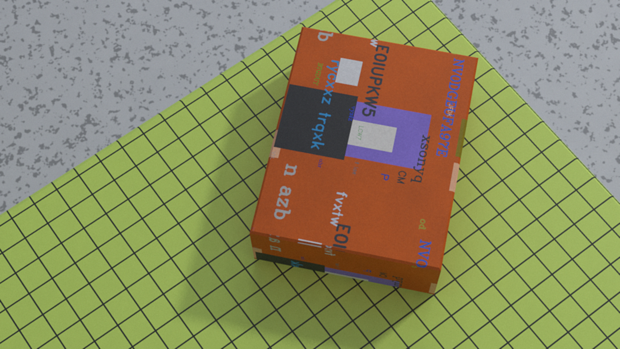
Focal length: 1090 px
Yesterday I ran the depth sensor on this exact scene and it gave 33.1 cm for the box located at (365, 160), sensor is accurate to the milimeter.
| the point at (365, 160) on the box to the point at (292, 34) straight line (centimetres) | 6.8 |
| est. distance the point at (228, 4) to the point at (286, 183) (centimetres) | 77.4 |
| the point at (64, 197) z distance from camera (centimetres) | 35.4 |
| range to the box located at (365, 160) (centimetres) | 33.1 |
